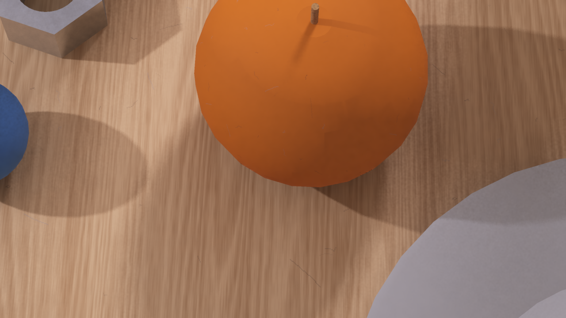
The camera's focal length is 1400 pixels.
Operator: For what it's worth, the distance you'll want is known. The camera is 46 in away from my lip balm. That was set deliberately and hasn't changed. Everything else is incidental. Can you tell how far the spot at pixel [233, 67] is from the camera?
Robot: 18.3 in
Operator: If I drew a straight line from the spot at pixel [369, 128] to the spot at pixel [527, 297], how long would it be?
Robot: 3.5 in
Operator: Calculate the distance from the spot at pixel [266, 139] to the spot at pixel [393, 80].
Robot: 1.8 in
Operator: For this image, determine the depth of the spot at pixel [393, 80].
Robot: 18.3 in
